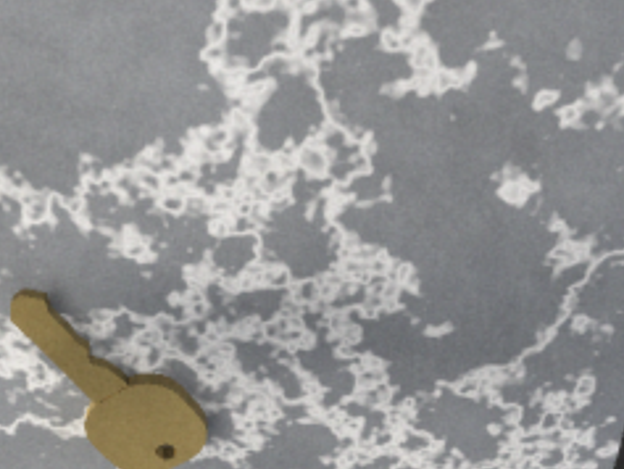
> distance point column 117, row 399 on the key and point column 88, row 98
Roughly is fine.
2 inches
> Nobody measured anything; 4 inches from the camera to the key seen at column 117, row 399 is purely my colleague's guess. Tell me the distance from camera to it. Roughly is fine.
7 inches
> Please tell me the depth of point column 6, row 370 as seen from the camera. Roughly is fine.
7 inches
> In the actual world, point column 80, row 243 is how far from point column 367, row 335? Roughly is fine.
2 inches
